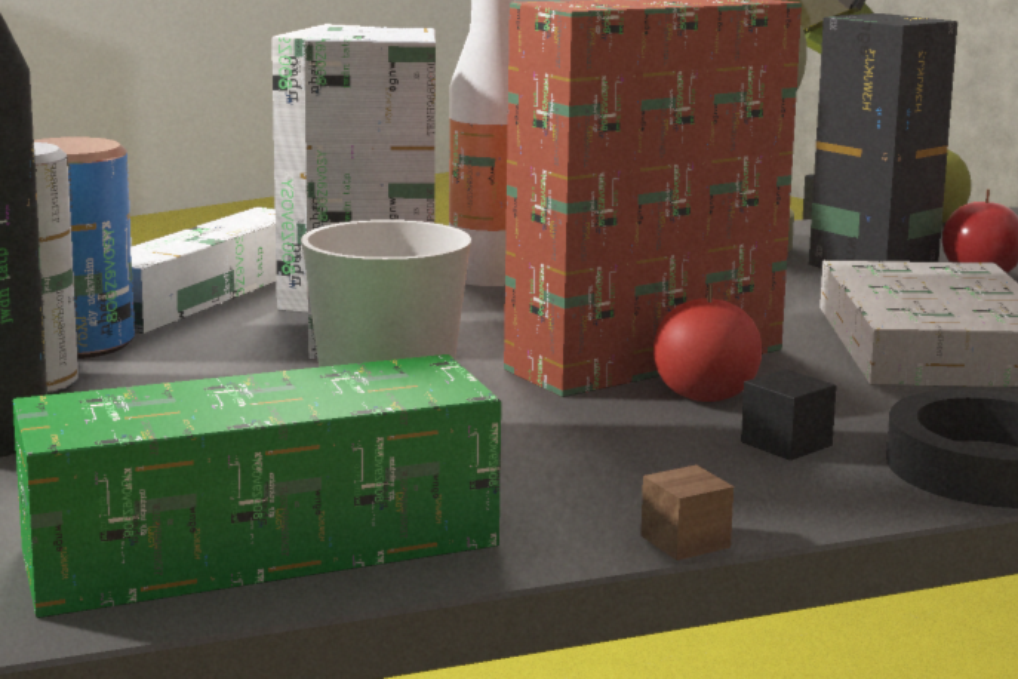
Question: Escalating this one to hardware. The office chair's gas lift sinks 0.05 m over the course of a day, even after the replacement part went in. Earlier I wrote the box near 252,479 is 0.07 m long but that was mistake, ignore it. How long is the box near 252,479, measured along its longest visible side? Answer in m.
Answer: 0.19 m.

